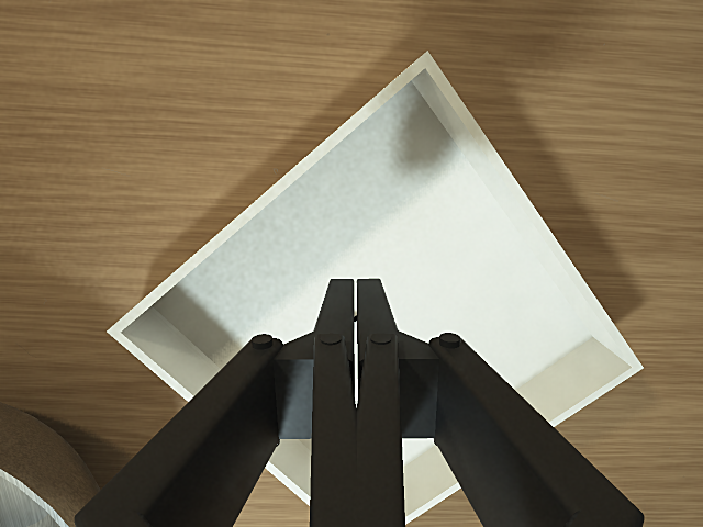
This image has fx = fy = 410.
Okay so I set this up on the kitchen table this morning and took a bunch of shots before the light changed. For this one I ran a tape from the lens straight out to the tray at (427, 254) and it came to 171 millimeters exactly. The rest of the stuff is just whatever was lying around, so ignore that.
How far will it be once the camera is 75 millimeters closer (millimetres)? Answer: 96 millimeters.
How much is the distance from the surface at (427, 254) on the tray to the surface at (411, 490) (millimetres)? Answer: 110 millimeters.
